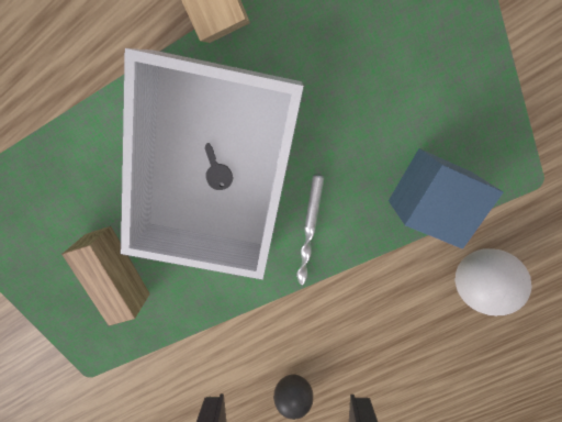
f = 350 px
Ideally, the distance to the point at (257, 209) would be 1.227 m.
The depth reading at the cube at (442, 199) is 0.256 m.
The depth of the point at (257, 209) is 0.314 m.
